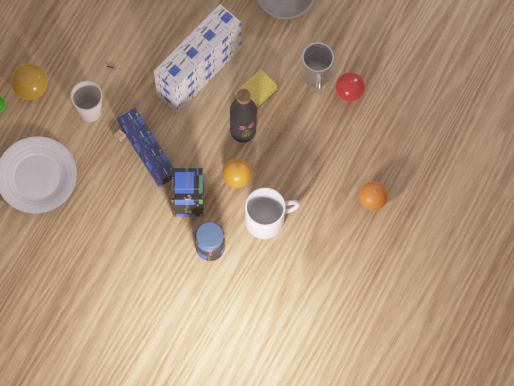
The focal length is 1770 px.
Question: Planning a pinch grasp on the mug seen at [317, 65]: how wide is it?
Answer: 0.07 m.

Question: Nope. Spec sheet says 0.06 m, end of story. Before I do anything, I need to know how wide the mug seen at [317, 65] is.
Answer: 0.06 m.

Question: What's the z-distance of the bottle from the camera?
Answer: 3.29 m.

